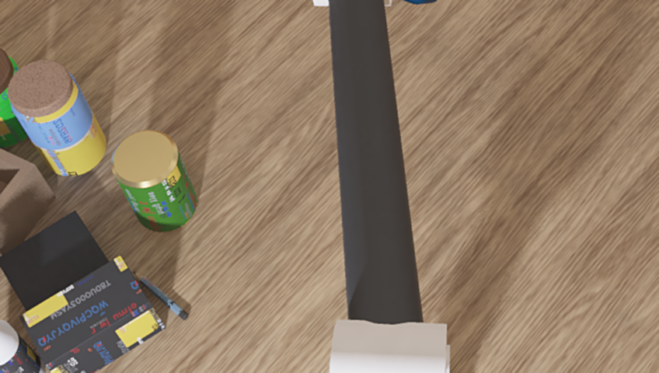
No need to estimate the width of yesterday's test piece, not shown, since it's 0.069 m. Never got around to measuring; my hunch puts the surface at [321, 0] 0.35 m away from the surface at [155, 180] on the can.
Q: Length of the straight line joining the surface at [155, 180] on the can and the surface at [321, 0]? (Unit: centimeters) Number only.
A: 30.6
